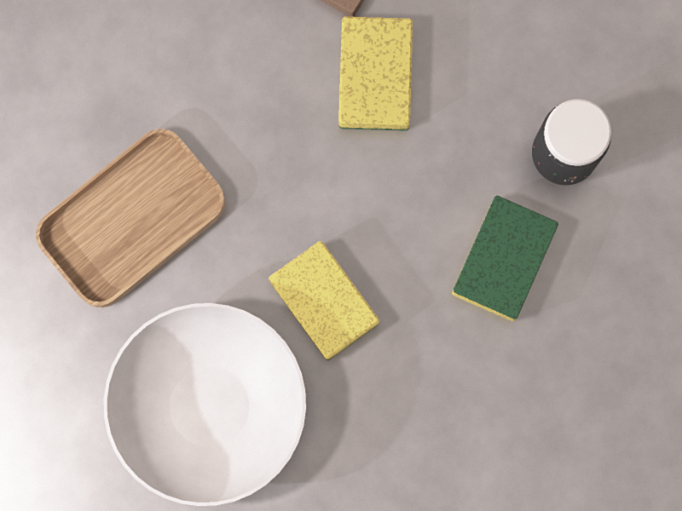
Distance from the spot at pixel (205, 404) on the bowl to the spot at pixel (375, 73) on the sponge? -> 36 centimetres
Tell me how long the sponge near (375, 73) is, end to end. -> 11 centimetres
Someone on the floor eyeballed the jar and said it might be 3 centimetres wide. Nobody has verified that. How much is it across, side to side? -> 6 centimetres
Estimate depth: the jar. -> 158 centimetres
